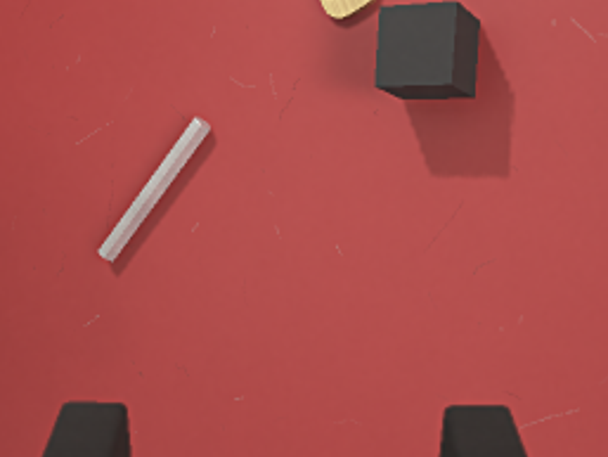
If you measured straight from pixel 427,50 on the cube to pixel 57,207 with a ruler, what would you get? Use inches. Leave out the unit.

7.4

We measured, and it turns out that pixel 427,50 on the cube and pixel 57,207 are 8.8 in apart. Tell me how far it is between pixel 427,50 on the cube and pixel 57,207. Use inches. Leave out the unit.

8.8

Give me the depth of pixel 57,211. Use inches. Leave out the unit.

18.8

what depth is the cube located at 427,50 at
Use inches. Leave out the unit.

14

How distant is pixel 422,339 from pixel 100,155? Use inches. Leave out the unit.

7.7

